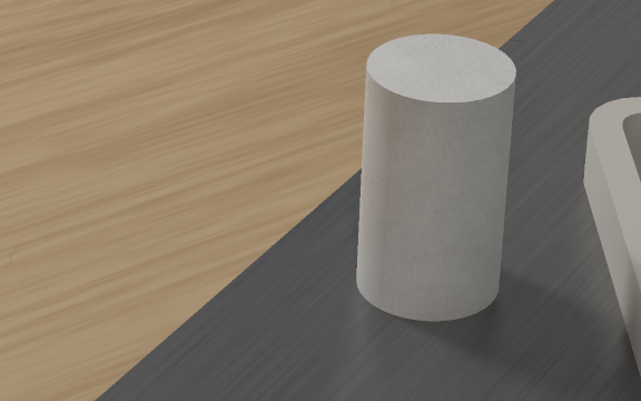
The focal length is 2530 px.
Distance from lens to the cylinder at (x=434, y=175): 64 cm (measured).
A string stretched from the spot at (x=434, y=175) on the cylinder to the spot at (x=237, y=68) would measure 16.4 cm.
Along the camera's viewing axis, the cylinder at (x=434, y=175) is 64 cm out.
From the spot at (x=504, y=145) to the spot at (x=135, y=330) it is 10.7 cm.
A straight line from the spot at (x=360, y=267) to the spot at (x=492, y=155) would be 5.2 cm long.
